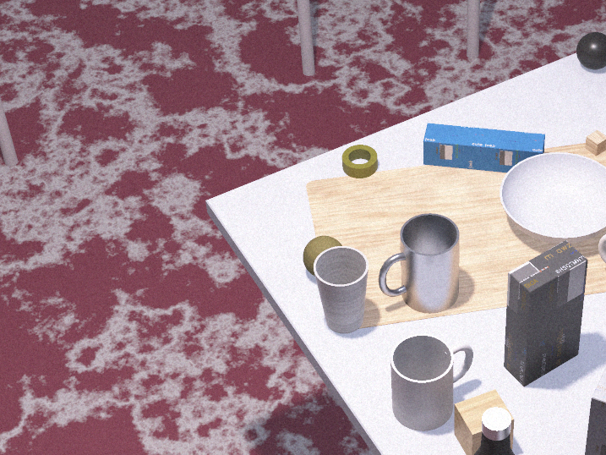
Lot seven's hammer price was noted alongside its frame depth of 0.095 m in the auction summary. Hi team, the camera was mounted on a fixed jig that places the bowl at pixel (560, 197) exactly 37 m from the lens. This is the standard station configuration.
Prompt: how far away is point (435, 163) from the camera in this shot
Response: around 2.13 m

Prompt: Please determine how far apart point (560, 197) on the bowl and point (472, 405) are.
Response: around 0.43 m

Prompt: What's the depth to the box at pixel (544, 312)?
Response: around 1.76 m

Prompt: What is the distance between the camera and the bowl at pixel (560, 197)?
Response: I think there's been a mix-up: it looks like 2.06 m, not 37 m.

